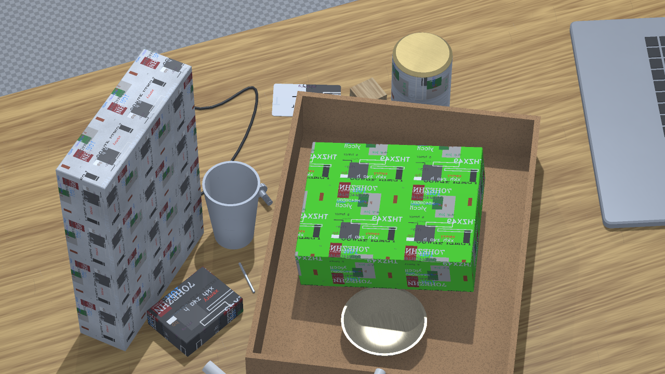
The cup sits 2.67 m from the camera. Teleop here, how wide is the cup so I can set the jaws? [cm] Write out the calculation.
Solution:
Depth ≈ 267.0 cm (as stated)
Opposite edges: (207, 205), (257, 205)
Size in the image = 257 − 207 = 50 px
Focal length ≈ 2270 px
Real size = depth × size in the image / focal length = 267.0 × 50 / 2270 = 5.9 cm
